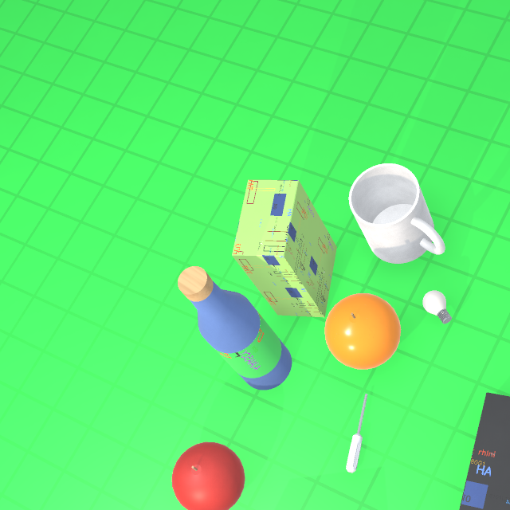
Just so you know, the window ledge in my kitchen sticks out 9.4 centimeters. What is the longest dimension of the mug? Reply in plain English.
The longest visible dimension of the mug is 11.8 centimeters.
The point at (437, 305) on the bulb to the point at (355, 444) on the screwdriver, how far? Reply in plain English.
A string stretched from the point at (437, 305) on the bulb to the point at (355, 444) on the screwdriver would measure 17.4 centimeters.
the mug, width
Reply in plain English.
The mug measures 7.5 centimeters across.
